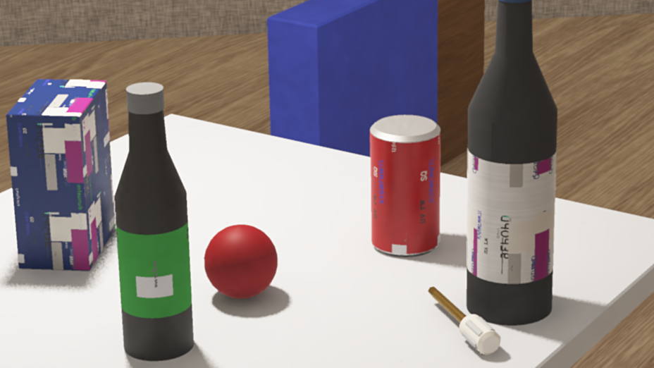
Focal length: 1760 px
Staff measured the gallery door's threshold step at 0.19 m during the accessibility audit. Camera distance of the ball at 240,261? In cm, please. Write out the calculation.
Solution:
Real span ≈ 6.5 cm
Endpoints: (214, 287), (266, 235)
Span in the image = sqrt((266 - 214)^2 + (287 - 235)^2) = 74 px
Depth = focal length * real span / span in the image = 1760 * 6.5 / 74 = 154.6 cm
